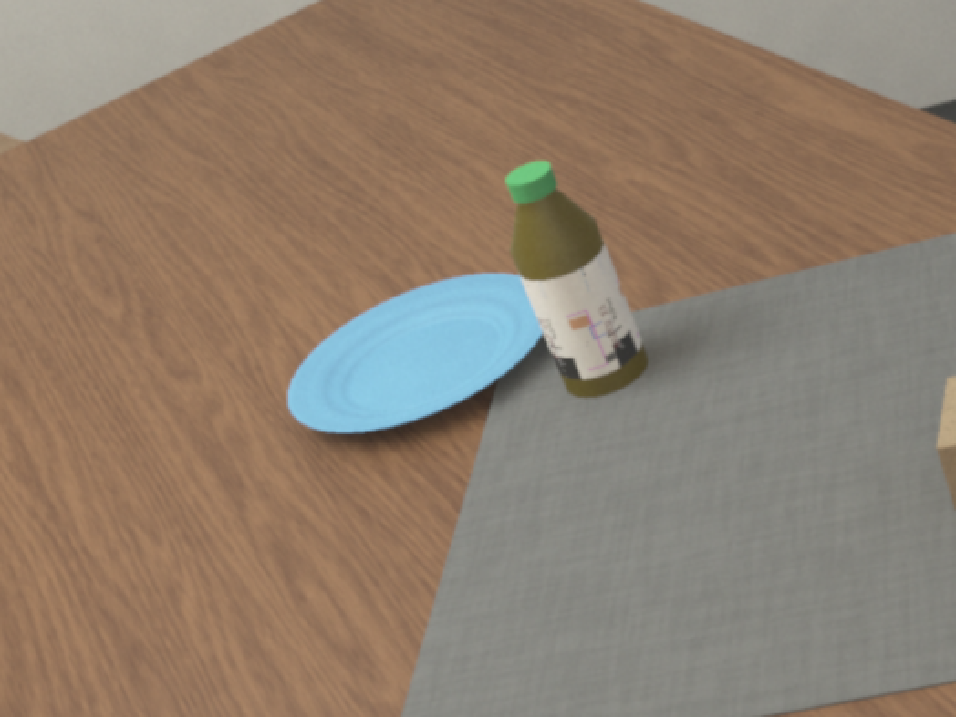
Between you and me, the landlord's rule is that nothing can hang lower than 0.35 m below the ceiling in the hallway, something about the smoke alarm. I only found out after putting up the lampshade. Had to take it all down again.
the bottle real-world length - 0.16 m.
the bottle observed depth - 1.25 m.
